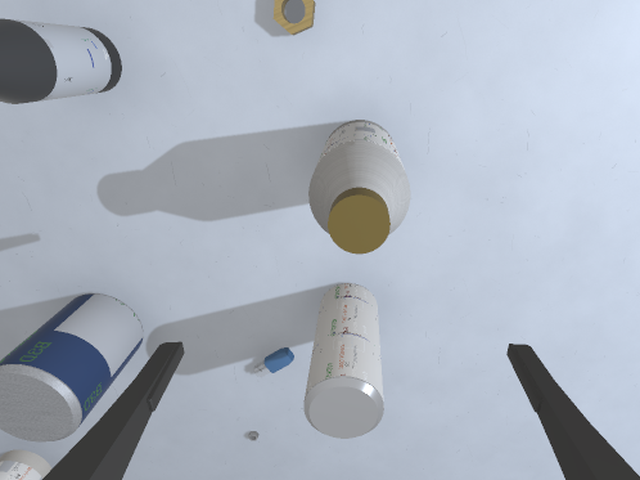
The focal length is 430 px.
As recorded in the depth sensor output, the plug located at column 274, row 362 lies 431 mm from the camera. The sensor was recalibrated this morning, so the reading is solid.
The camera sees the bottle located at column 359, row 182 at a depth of 229 mm.
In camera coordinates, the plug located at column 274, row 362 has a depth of 431 mm.
